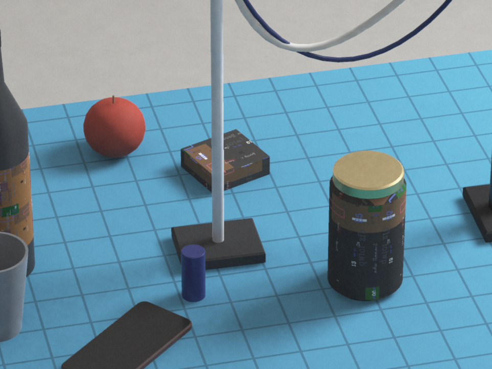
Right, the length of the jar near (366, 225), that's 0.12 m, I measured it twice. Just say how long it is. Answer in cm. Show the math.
Real span = 12.0 cm, as given
So the length is 12.0 cm.
